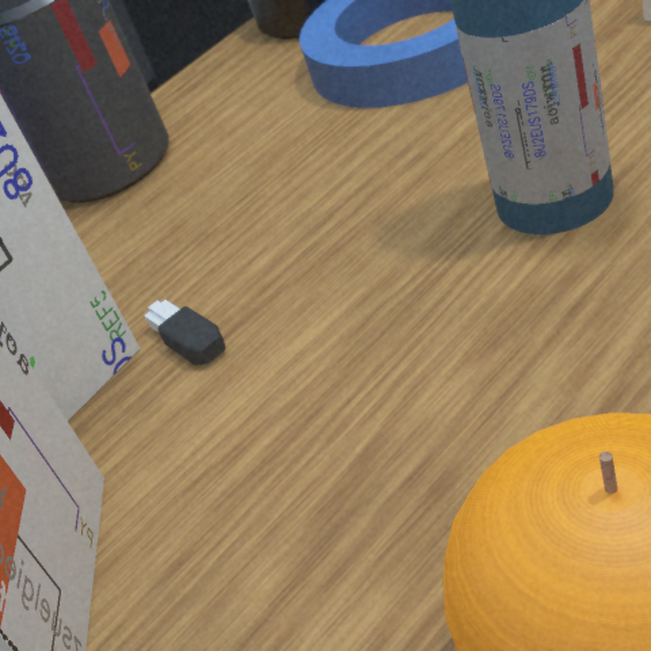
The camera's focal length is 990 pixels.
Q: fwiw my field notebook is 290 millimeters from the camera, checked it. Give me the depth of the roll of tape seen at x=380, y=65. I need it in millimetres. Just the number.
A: 482
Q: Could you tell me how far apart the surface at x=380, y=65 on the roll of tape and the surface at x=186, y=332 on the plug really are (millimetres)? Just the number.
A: 180
